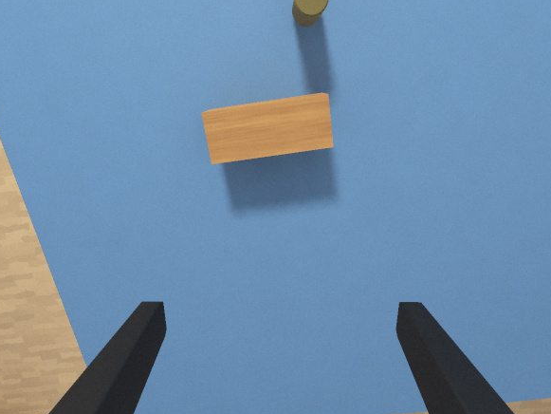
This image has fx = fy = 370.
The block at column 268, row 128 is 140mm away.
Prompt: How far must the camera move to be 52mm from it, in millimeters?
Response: 88mm

